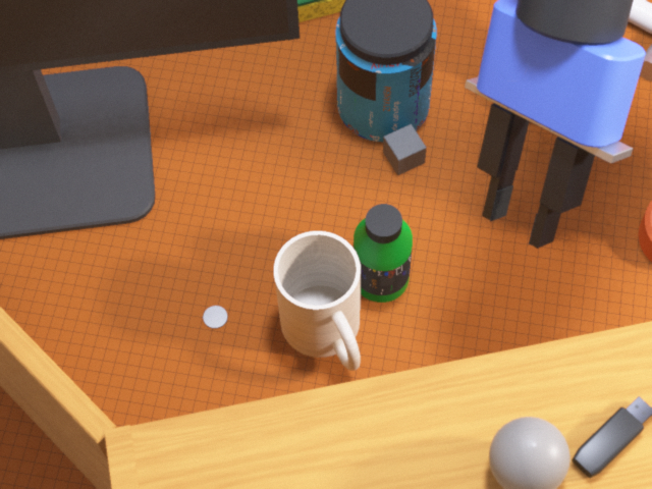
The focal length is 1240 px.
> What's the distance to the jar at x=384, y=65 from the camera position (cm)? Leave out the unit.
105.2
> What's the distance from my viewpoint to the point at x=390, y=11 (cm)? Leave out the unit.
105.9
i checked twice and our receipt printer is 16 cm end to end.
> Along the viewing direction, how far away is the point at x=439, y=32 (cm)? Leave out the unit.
121.6
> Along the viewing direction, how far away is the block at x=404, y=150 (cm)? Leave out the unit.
112.2
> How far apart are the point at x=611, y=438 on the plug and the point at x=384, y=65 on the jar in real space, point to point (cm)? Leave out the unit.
46.5
